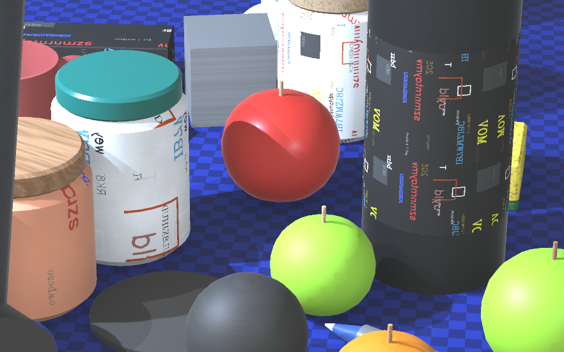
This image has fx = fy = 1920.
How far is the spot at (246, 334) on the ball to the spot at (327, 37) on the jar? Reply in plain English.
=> Straight-line distance, the spot at (246, 334) on the ball to the spot at (327, 37) on the jar: 332 mm.
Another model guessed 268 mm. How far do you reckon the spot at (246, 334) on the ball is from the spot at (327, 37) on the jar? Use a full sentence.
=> In the real scene, the spot at (246, 334) on the ball and the spot at (327, 37) on the jar are separated by 332 mm, point to point.
